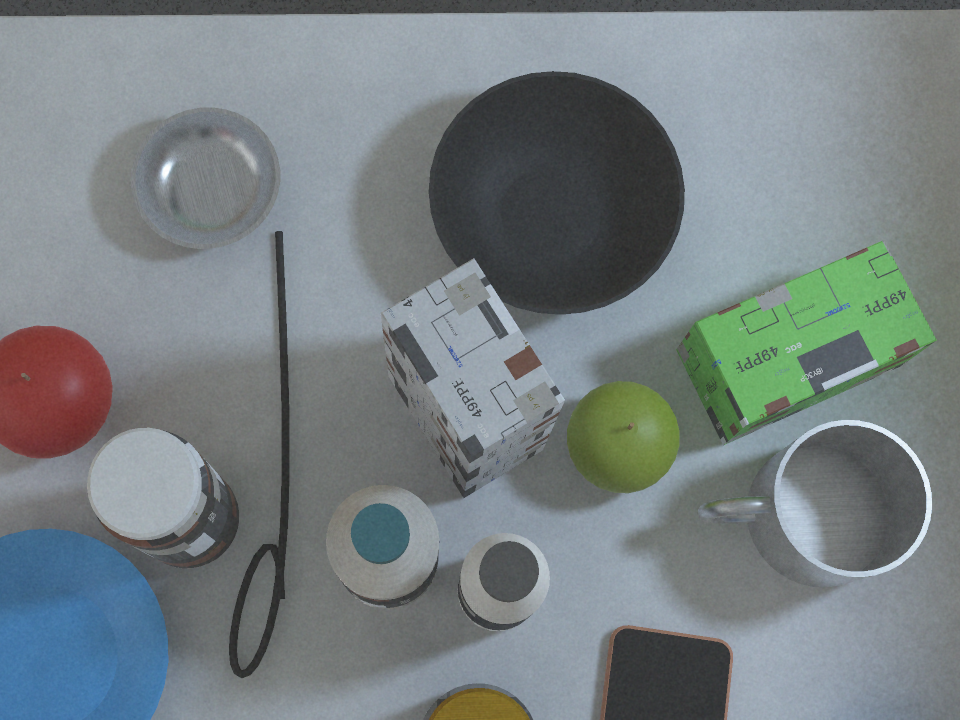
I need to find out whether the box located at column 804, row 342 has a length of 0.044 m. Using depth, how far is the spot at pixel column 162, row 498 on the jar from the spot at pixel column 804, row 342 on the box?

0.372 m

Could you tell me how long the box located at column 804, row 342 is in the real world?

0.136 m

